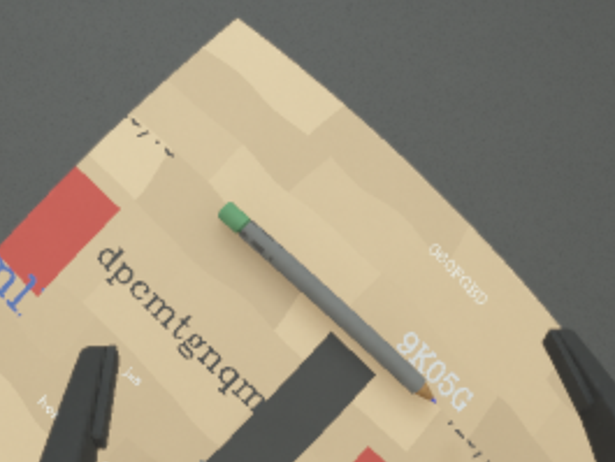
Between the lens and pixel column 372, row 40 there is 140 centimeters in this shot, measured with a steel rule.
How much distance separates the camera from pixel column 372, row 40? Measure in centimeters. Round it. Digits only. 140
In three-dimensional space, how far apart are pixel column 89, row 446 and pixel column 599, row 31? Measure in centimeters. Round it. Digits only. 202
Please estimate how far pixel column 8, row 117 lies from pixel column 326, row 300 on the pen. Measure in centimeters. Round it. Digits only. 132
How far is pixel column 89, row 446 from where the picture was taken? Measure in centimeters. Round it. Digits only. 9
